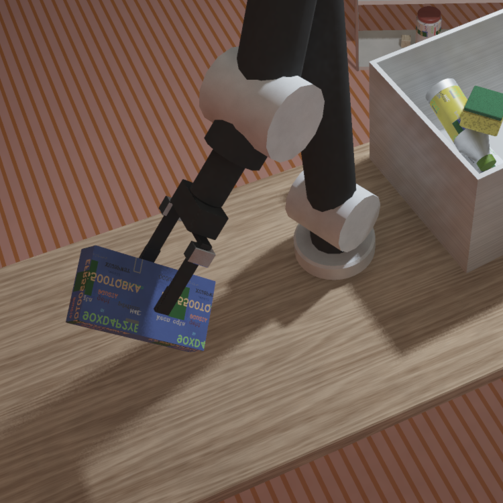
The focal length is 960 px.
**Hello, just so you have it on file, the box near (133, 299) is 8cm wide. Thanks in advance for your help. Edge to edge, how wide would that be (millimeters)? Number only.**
80

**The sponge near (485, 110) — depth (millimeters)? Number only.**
1235

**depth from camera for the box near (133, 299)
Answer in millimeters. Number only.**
970

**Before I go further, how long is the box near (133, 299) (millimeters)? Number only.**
148

